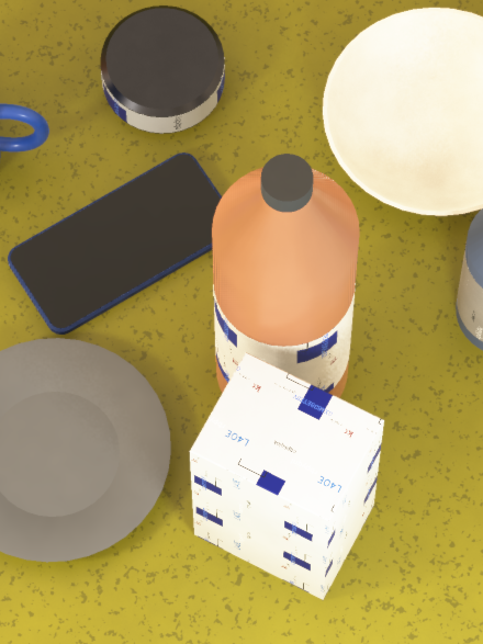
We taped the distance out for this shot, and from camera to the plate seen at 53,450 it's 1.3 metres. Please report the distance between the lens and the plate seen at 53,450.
1.3 metres
